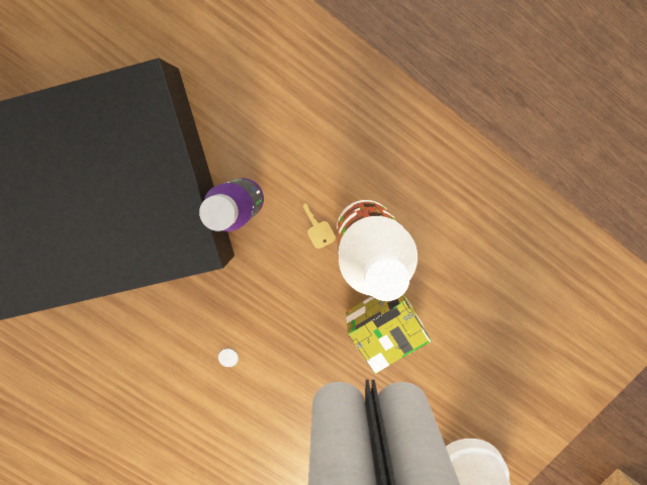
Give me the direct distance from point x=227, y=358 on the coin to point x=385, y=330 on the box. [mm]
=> 200 mm
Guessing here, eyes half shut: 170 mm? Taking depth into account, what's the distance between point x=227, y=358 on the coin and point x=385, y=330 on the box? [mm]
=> 200 mm
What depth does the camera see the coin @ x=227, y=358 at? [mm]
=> 503 mm
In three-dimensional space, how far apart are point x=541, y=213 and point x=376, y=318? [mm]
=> 218 mm
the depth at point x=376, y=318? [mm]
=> 425 mm
